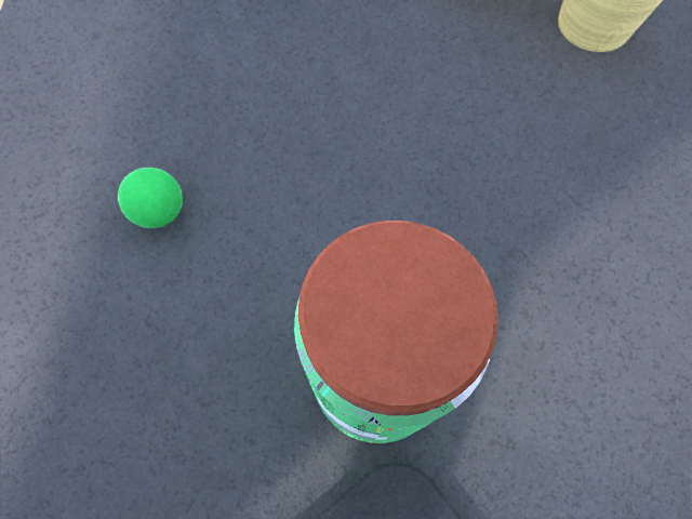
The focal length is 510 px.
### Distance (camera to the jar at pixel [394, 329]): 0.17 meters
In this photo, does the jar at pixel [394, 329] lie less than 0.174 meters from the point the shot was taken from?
Yes

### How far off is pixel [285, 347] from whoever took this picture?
The camera is 0.305 meters from pixel [285, 347].

